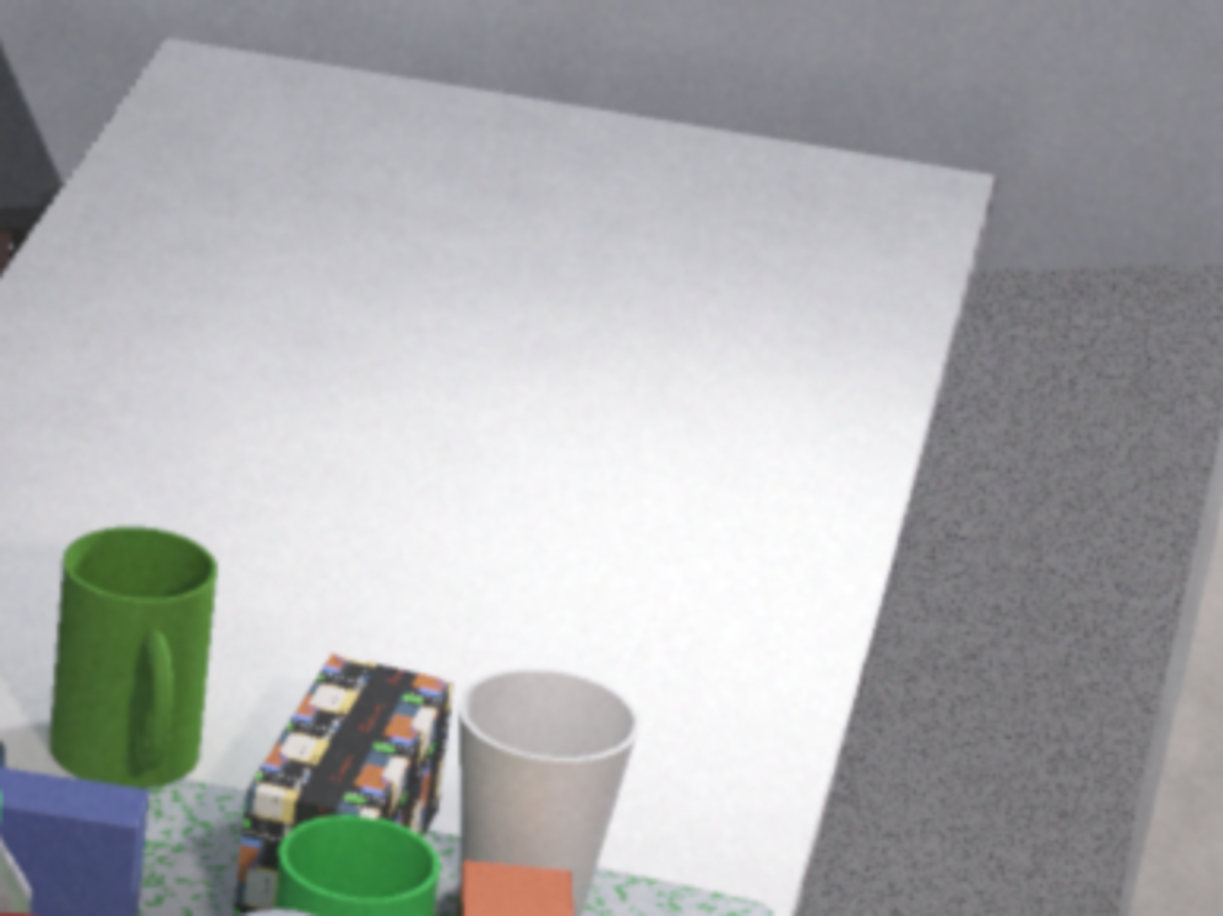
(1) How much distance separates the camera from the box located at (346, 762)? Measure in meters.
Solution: About 2.29 metres.
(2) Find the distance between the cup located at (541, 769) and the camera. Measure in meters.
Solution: Roughly 2.25 metres from the viewpoint.
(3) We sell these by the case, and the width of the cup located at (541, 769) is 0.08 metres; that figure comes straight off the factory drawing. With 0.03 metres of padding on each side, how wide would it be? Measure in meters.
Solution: That comes to 0.14 metres.
